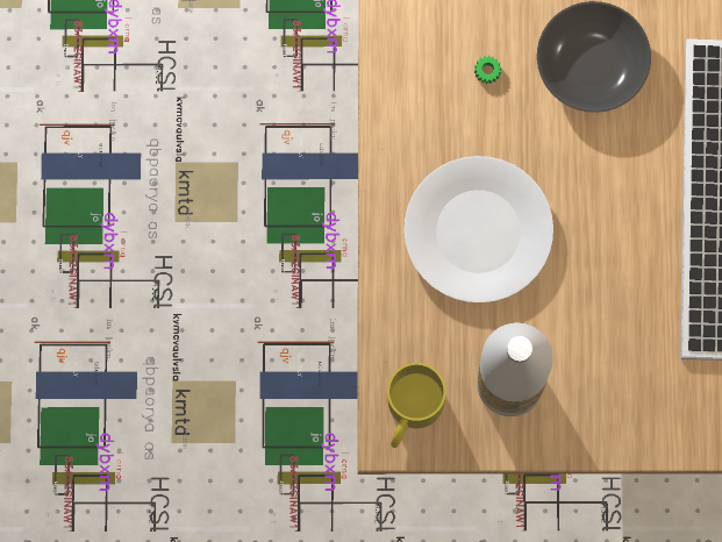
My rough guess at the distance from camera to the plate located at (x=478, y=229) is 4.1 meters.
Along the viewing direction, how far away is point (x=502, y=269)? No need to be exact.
3.5 meters
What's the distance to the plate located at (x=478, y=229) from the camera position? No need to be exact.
3.5 meters
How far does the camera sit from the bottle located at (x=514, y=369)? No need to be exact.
3.2 meters
